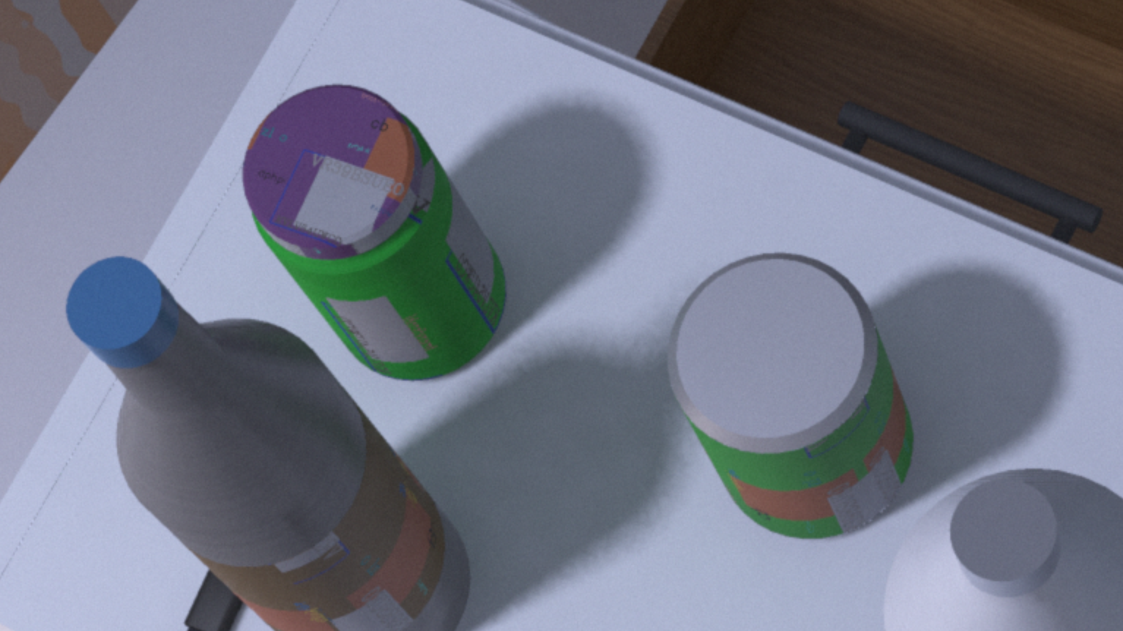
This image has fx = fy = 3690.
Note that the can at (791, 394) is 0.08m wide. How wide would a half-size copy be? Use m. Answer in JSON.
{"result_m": 0.04}
